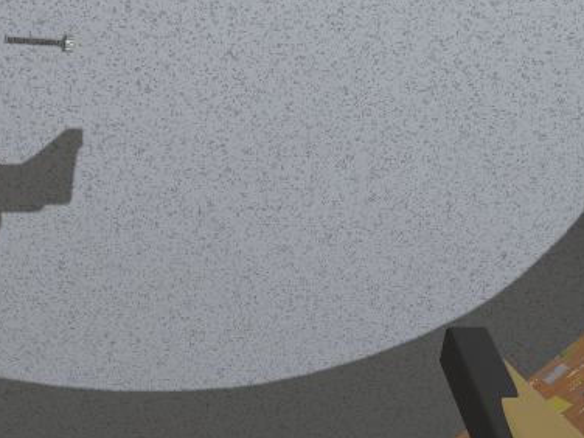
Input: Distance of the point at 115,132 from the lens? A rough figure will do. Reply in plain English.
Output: The distance from the camera to the point at 115,132 is 34 centimetres.
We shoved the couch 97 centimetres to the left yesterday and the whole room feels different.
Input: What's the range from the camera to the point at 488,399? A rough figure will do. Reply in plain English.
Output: The point at 488,399 has a depth from the camera of 11 centimetres.
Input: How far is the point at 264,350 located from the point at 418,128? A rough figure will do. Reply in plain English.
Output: In the real scene, the point at 264,350 and the point at 418,128 are separated by 15 centimetres, point to point.
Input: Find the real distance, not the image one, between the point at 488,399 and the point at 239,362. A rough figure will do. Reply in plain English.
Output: Taking depth into account, the point at 488,399 and the point at 239,362 are 34 centimetres apart.
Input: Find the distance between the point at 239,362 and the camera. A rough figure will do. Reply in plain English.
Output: The range from the camera to the point at 239,362 is 44 centimetres.
